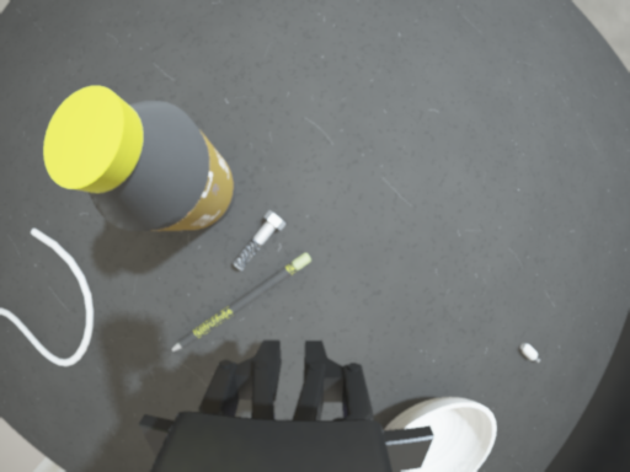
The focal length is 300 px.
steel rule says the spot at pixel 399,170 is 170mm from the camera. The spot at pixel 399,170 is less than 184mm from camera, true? Yes
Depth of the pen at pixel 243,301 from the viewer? Around 156mm
